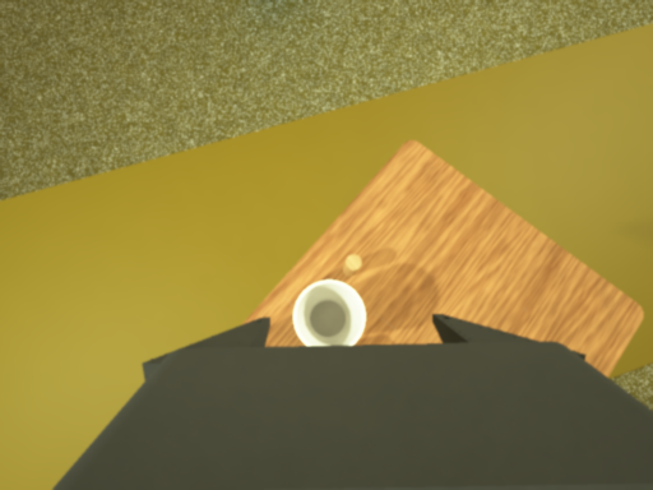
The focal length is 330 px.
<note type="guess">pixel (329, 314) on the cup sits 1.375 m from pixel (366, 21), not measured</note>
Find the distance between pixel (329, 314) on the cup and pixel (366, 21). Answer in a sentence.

The segment joining pixel (329, 314) on the cup and pixel (366, 21) has a length of 1.86 m.

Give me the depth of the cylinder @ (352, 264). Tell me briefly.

The depth of the cylinder @ (352, 264) is 0.442 m.

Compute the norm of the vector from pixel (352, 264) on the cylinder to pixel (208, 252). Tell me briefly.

Straight-line distance, pixel (352, 264) on the cylinder to pixel (208, 252): 0.224 m.

